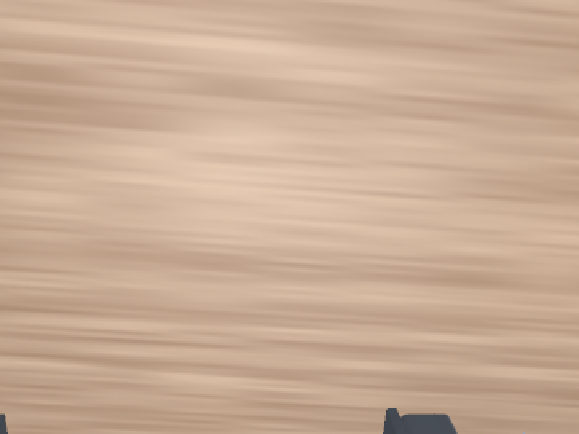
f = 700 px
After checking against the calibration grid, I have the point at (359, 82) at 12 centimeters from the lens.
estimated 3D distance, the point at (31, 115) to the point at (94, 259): 3 centimeters
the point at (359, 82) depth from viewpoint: 12 centimeters
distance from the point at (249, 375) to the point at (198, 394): 1 centimeter
